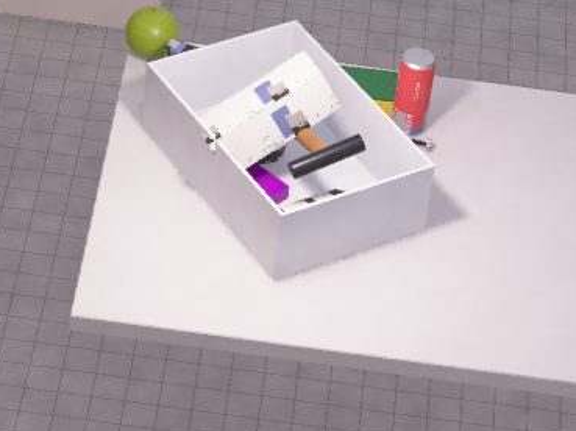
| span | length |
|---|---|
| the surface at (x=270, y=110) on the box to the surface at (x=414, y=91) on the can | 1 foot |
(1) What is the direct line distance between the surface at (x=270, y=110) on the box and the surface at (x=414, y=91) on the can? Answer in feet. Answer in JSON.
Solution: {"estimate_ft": 1}
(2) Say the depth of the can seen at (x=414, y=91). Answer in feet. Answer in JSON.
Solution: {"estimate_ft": 15}
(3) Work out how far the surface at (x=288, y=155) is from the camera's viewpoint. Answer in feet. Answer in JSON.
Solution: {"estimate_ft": 15}
